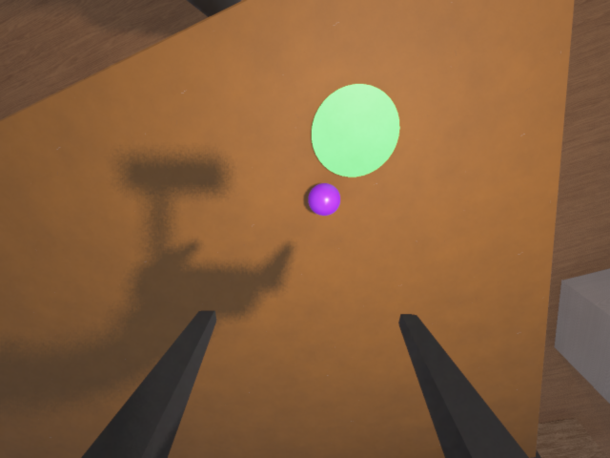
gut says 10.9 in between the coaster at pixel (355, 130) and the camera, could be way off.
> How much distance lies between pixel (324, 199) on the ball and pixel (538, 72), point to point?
Roughly 10.3 in.
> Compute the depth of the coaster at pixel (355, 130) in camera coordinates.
Roughly 11.8 in.
